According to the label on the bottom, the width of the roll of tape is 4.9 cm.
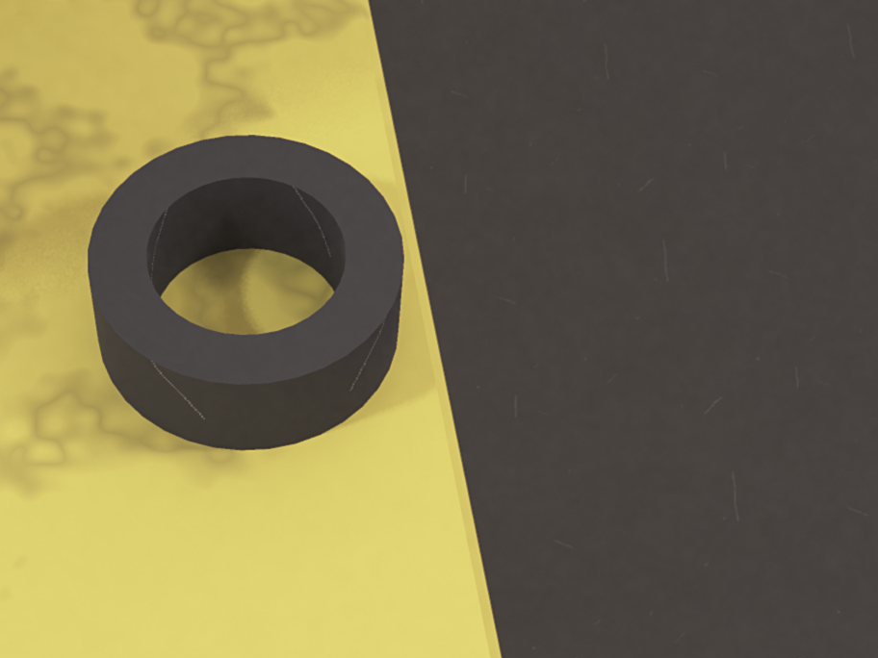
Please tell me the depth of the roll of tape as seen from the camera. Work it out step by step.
Physical size: about 4.9 cm (your figure)
Opposite edges: (90, 292), (400, 292)
Size in pixels = 400 - 90 = 310 px
Focal length: about 1840 px
Distance = focal length * physical size / size in pixels = 1840 * 4.9 / 310 = 29.1 cm
